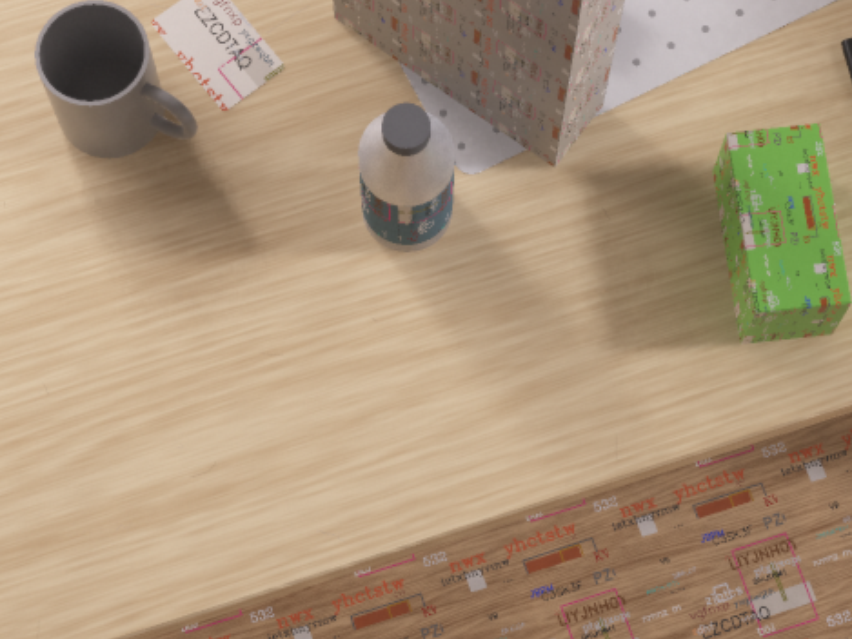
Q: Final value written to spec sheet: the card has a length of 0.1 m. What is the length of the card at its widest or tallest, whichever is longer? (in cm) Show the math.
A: Physical span = 10.0 cm (as stated)
Answer: 10.0 cm
